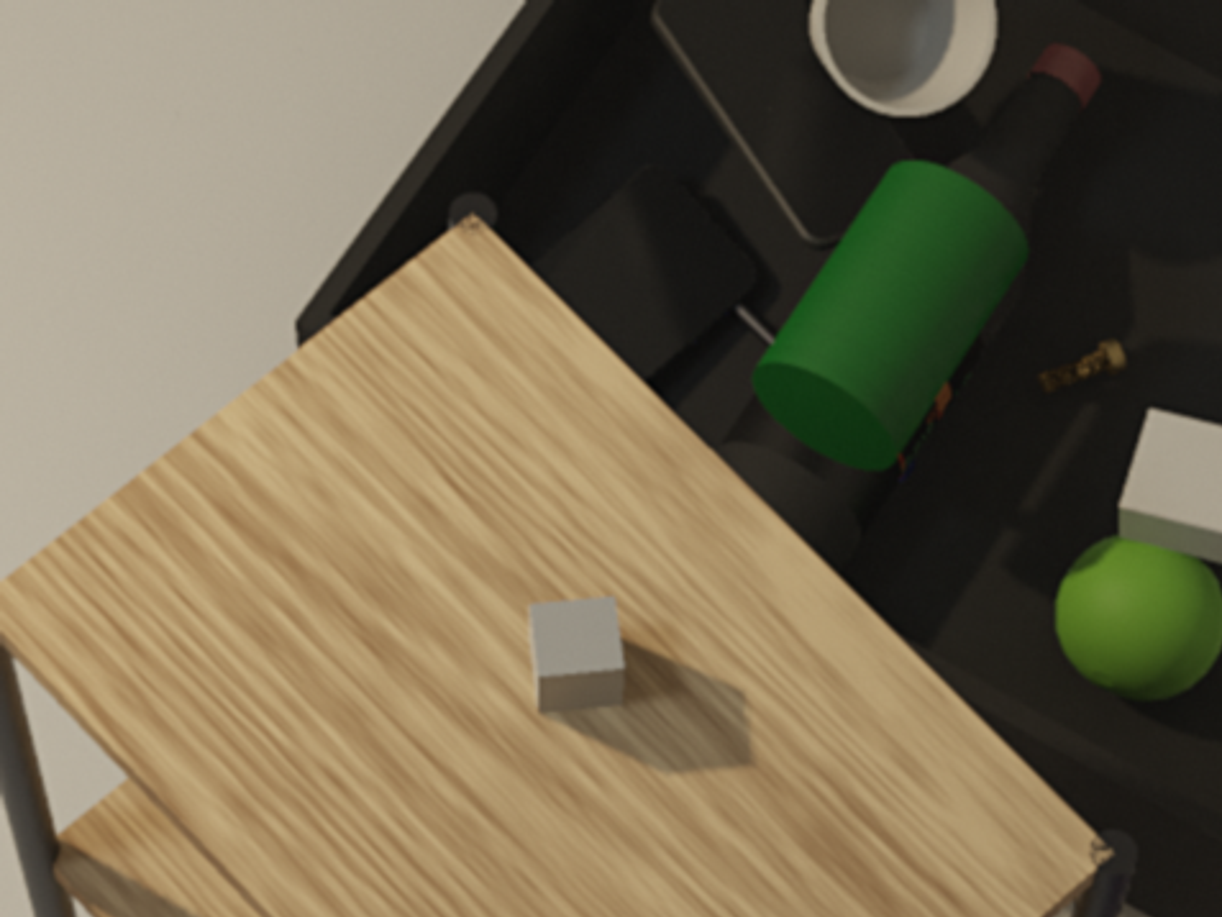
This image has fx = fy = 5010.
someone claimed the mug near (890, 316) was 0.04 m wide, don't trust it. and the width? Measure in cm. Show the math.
Depth ≈ 214.4 cm
Endpoints: (824, 269), (958, 359)
Span in pixels = √((958 − 824)² + (359 − 269)²) = 161 px
True span = depth × span in pixels ÷ focal length = 214.4 × 161 ÷ 5010 = 6.9 cm
